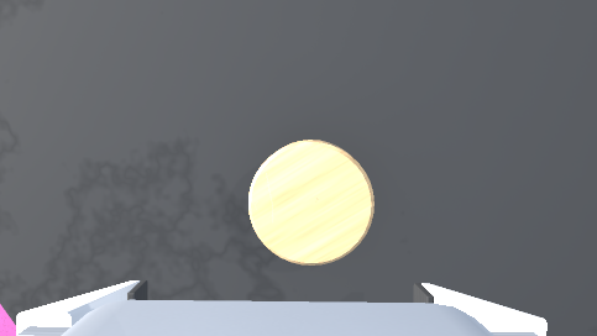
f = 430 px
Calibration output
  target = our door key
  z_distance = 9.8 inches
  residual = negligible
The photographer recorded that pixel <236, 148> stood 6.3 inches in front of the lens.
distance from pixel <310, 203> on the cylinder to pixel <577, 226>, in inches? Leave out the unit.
3.9
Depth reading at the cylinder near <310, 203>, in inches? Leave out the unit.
5.6
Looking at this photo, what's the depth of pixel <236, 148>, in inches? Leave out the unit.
6.3
